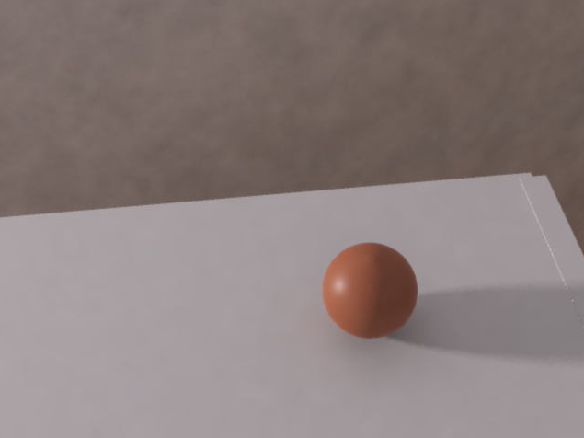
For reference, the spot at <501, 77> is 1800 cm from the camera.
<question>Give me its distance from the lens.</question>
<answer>About 101.9 cm, going by the photo. Is 1800 cm a typo?</answer>
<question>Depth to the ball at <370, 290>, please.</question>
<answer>35.1 cm.</answer>
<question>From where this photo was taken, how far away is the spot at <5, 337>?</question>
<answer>38.4 cm.</answer>
